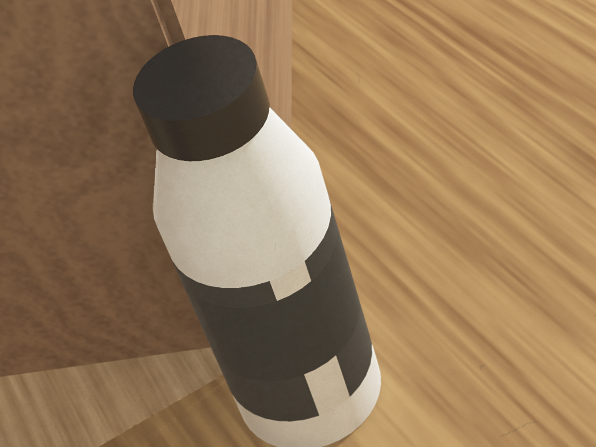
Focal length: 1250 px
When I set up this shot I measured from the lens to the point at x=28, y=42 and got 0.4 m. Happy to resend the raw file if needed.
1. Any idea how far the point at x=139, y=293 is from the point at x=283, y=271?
0.107 m.
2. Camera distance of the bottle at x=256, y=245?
0.39 m.
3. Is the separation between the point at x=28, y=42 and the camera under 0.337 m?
No.
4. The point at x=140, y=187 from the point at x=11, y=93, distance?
0.059 m.
